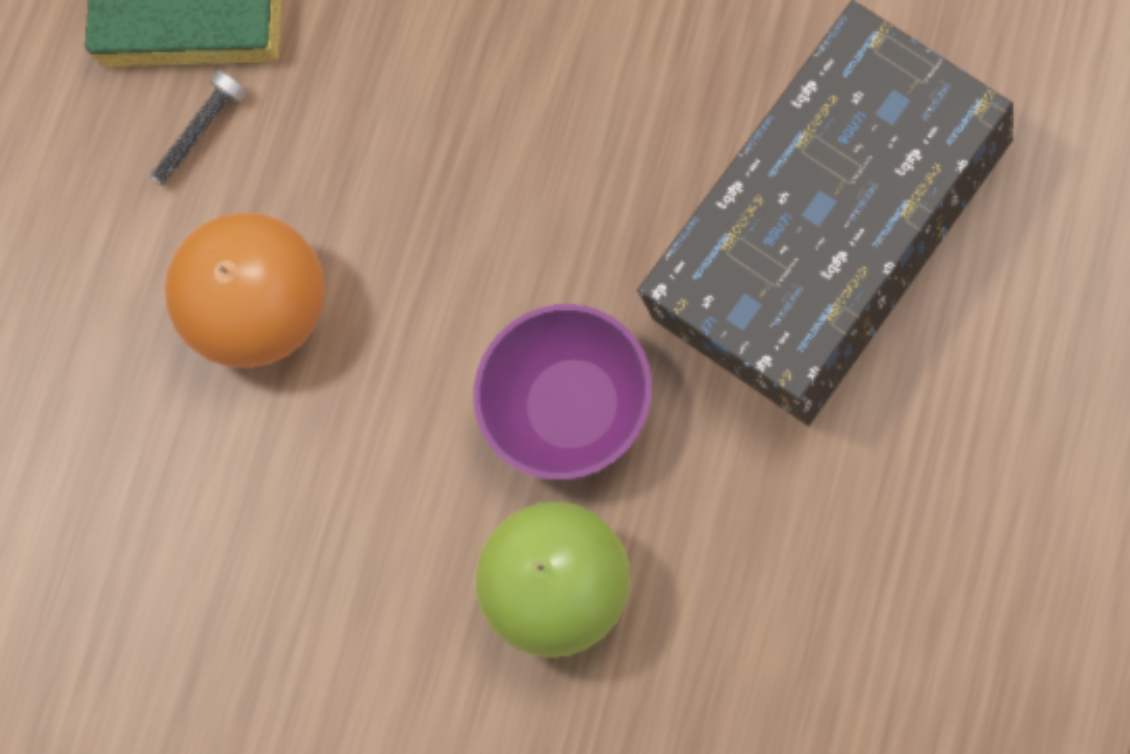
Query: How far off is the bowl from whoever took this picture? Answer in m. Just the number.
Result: 1.3
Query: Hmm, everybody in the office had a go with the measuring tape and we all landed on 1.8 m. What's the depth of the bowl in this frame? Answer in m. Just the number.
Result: 1.8
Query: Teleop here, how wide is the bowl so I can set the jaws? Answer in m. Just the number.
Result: 0.1
